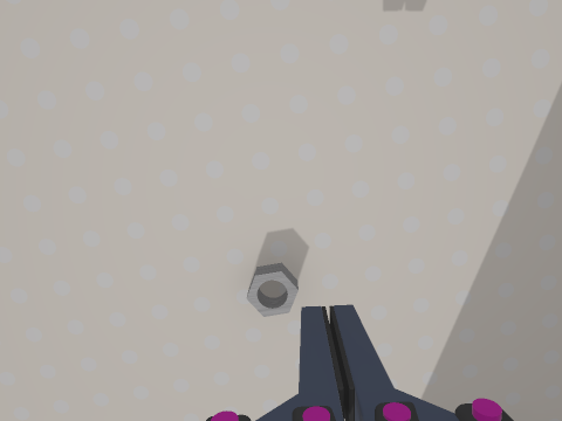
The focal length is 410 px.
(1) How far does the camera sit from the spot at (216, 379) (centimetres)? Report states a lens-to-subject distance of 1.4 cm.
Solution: Roughly 19.4 cm. The 1.4 cm figure must have the wrong number or unit.
